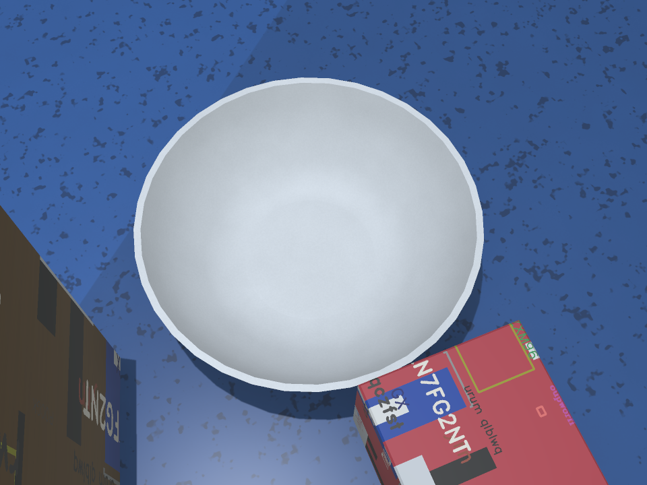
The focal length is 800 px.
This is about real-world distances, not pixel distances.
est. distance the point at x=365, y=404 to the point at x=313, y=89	15.6 centimetres.
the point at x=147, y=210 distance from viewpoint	35.2 centimetres.
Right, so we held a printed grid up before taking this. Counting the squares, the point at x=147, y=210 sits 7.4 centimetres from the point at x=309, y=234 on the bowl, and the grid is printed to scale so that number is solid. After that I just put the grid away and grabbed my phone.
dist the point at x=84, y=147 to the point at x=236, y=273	10.3 centimetres.
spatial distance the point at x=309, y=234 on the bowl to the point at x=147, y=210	7.4 centimetres.
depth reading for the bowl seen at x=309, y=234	36.2 centimetres.
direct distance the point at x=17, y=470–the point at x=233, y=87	23.8 centimetres.
